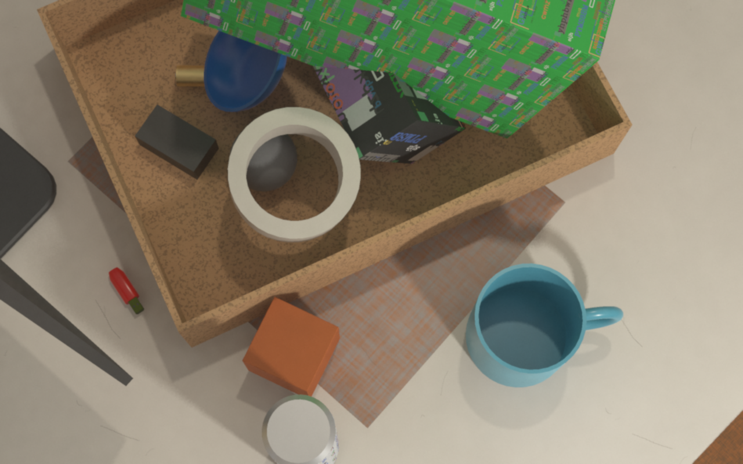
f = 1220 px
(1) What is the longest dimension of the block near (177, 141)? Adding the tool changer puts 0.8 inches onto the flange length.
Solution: About 2.5 inches.
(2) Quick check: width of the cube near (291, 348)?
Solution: About 2.4 inches.
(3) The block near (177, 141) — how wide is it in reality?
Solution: About 1.5 inches.
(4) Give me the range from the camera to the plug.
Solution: About 40 inches.
